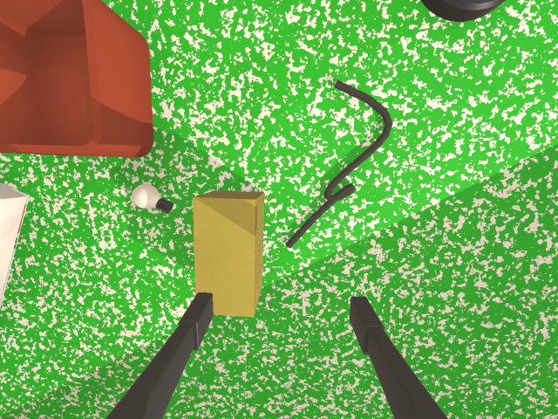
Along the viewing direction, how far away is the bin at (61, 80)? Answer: 0.25 metres
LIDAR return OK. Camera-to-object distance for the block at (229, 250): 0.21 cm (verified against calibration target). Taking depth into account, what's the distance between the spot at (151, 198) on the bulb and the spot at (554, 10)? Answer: 0.393 metres
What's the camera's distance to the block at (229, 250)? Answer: About 0.211 metres, going by the photo. Is 0.21 cm a typo?
